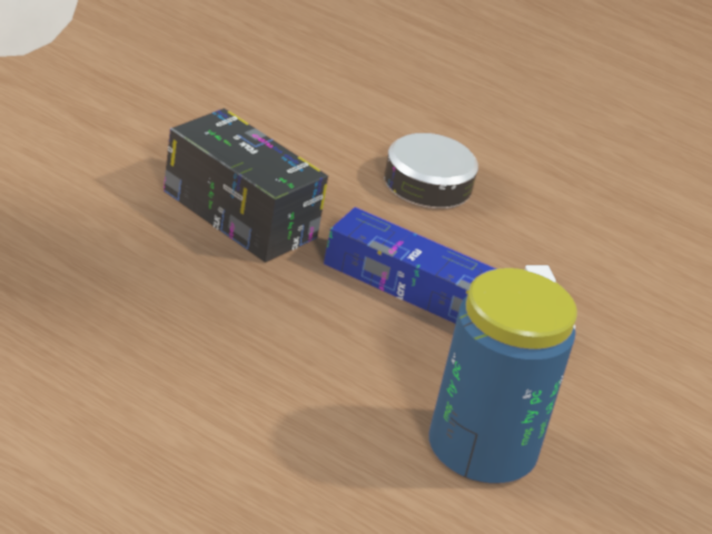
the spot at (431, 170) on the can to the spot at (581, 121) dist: 26.2 cm
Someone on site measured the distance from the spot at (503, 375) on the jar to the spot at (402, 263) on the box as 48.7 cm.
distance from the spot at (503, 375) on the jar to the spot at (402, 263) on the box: 48.7 cm
